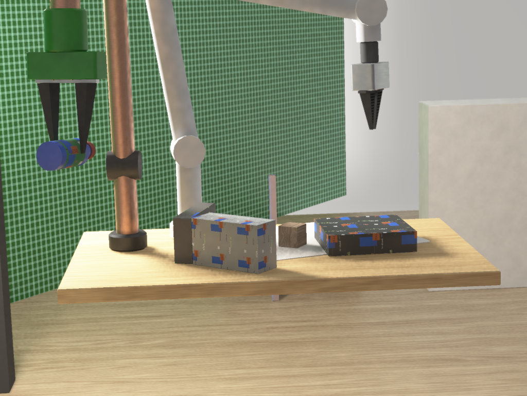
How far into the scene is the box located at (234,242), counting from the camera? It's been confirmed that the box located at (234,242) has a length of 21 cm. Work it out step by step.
Actual span ≈ 21.0 cm, as given
Opposite edges: (191, 238), (275, 247)
Span in the image = √((275 − 191)² + (247 − 238)²) = 84 px
Focal length ≈ 1120 px
Distance from the camera = focal length × actual span ÷ span in the image = 1120 × 21.0 ÷ 84 = 280.0 cm
